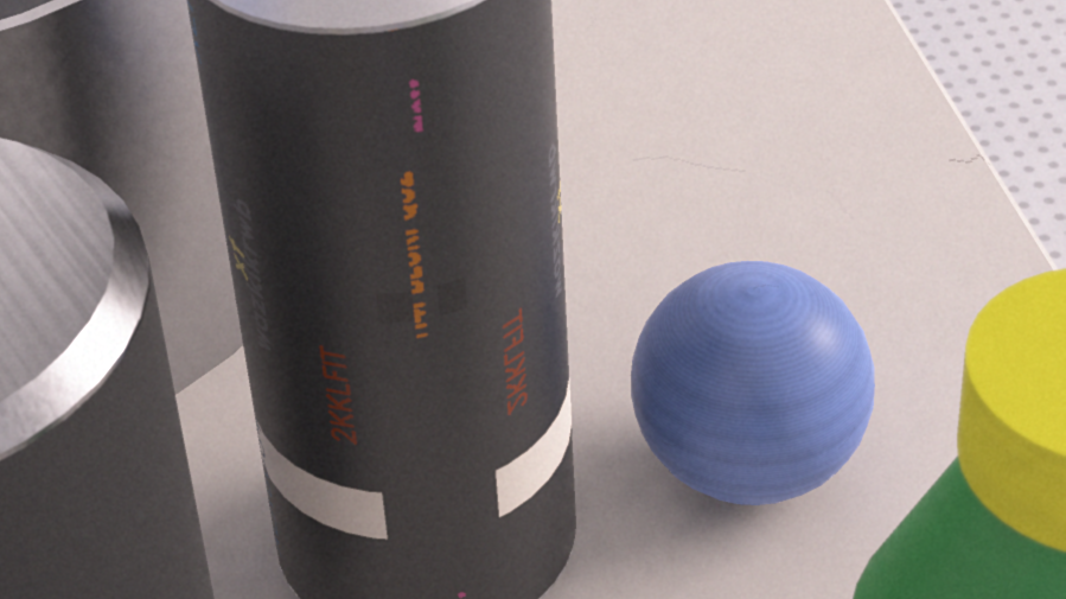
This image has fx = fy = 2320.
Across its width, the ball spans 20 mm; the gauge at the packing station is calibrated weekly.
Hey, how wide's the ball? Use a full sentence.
Width-wise, the ball comes in at 20 mm.

